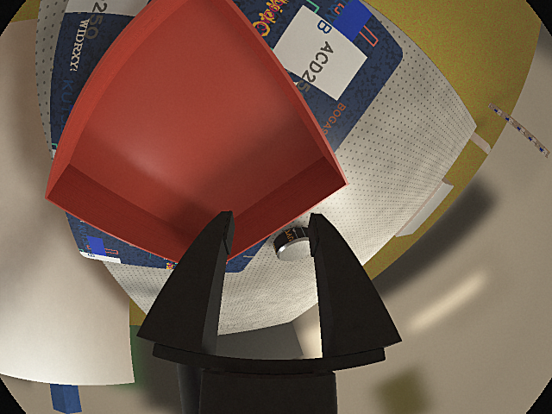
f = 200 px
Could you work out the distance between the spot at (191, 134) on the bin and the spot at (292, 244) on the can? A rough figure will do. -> Estimated: 26 cm.
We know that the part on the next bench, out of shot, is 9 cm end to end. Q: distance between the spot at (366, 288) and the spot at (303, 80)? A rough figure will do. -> About 21 cm, straight-line.
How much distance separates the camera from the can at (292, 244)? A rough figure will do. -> It's 37 cm away.
